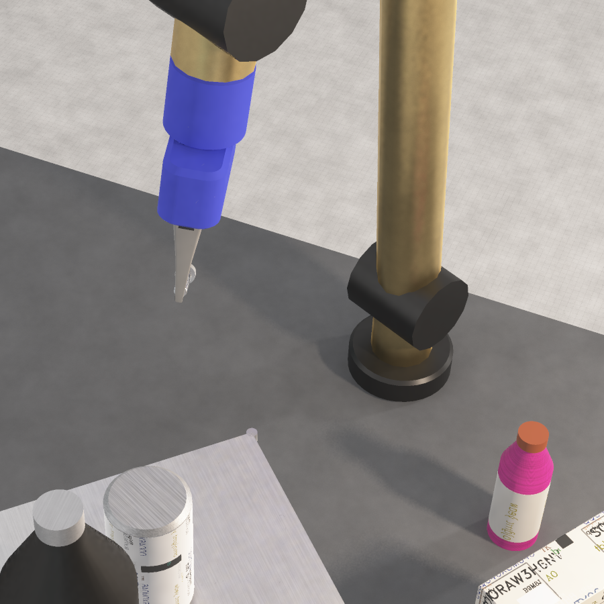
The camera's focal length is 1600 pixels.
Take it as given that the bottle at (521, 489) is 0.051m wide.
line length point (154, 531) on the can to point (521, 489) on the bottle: 0.544m.
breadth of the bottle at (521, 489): 0.051m.
